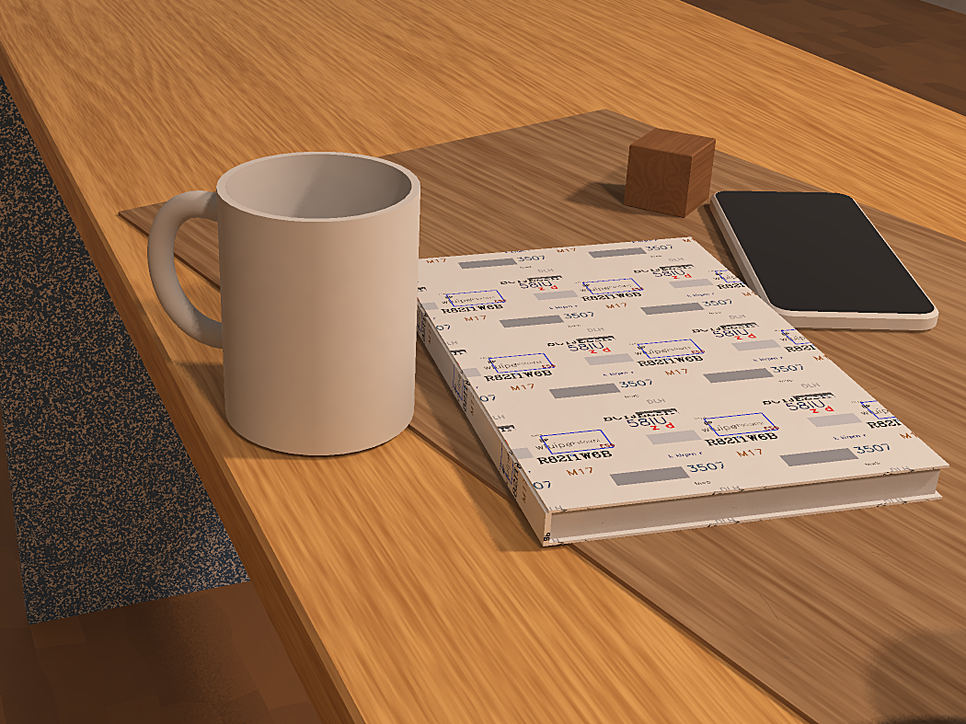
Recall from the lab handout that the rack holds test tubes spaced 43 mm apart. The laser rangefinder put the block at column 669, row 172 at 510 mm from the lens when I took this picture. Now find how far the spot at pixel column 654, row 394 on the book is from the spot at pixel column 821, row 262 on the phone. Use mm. 122
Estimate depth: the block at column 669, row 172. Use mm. 510
